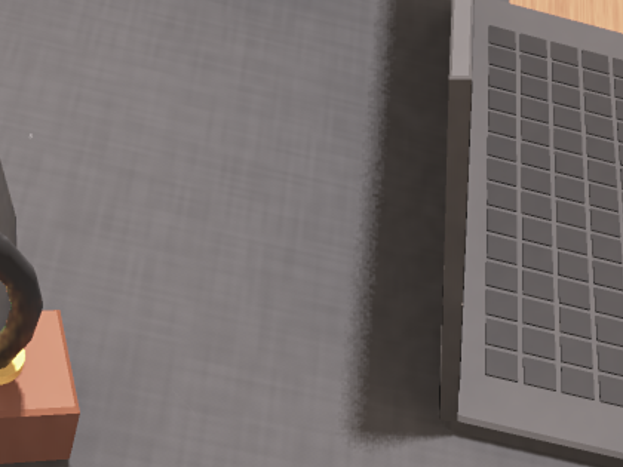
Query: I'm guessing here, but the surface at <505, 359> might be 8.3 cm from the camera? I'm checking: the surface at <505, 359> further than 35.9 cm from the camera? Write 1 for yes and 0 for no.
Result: 1
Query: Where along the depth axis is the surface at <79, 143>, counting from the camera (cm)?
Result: ~75.6 cm.
